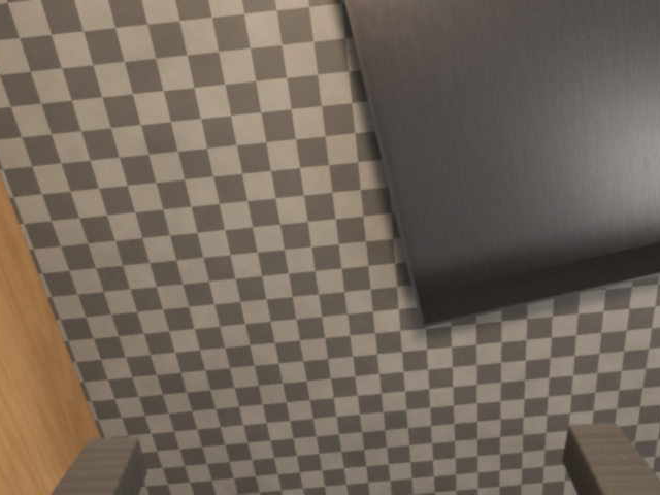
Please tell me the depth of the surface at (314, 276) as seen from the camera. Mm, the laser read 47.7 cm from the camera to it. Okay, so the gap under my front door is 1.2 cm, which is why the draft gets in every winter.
47.7 cm

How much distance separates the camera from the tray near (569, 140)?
41.9 cm

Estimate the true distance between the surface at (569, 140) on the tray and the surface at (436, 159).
10.3 cm

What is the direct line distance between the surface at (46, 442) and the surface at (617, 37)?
65.7 cm

